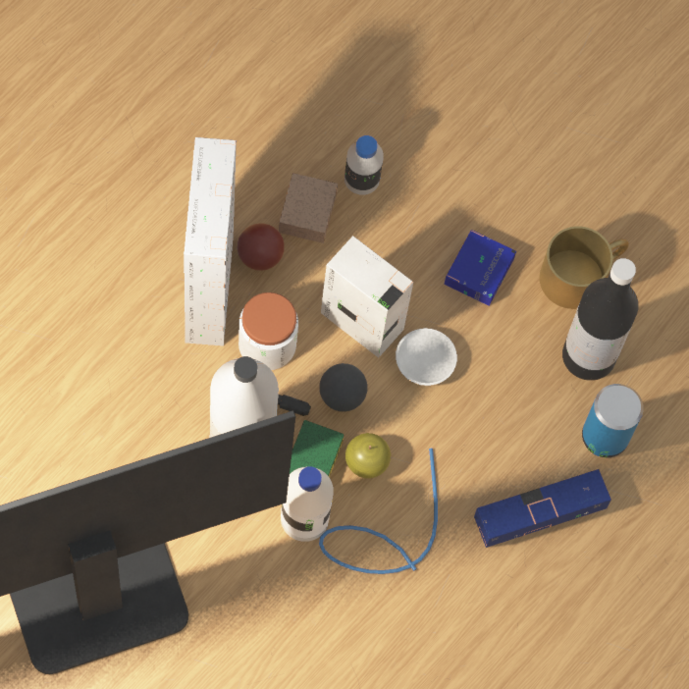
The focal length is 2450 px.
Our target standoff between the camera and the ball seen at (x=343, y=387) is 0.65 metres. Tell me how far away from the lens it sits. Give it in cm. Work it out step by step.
Physical span ≈ 6.6 cm
Endpoints: (326, 404), (360, 370)
Span in pixels = sqrt((360 - 326)^2 + (404 - 370)^2) = 48 px
Depth = focal length * physical span / span in pixels = 2450 * 6.6 / 48 = 336.9 cm
